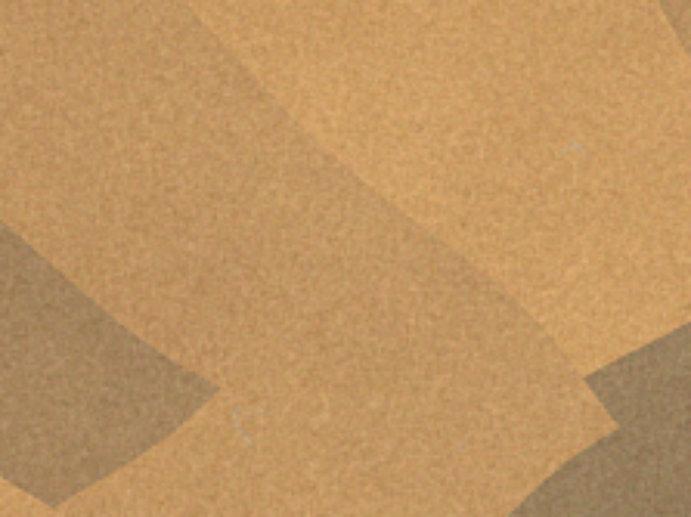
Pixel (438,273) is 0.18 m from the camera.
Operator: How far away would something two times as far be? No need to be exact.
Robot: That would be 0.36 m.
